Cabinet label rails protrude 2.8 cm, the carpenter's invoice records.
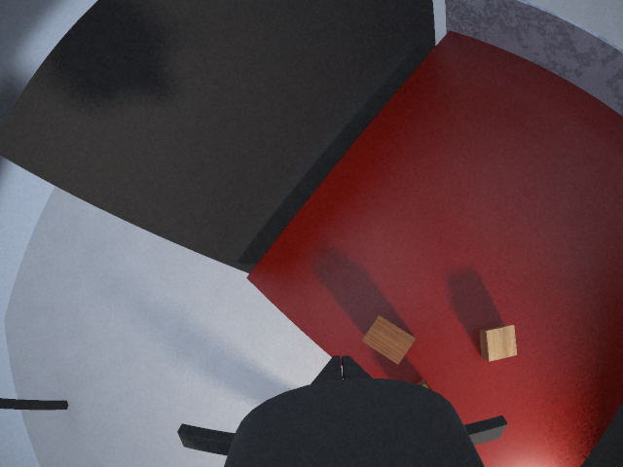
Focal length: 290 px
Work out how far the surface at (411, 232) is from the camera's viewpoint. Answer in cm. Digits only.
49.7
